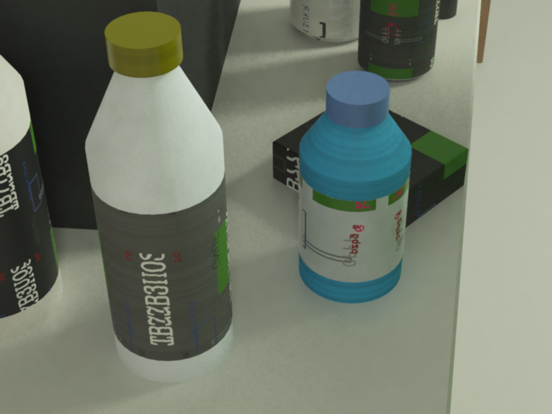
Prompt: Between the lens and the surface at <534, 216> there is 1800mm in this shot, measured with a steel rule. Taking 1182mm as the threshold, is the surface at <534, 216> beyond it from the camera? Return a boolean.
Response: True

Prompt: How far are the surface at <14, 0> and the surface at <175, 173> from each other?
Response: Straight line: 141mm.

